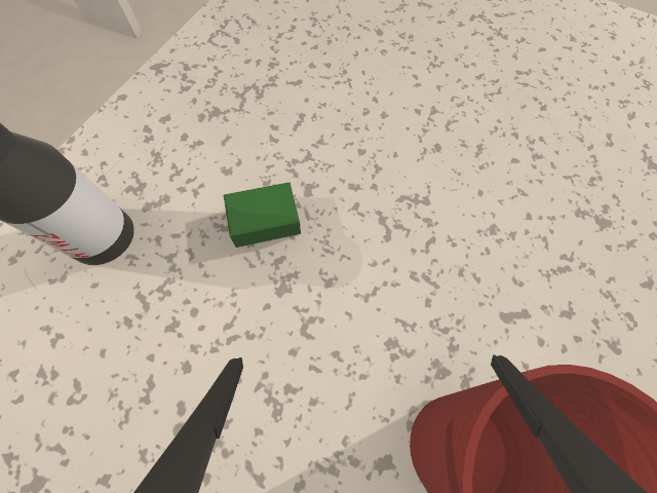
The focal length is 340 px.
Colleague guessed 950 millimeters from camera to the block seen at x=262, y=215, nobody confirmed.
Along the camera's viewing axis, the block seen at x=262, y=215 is 235 millimeters out.
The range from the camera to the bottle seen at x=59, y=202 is 181 millimeters.
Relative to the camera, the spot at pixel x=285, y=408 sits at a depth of 210 millimeters.
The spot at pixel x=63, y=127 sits 1242 millimeters from the camera.
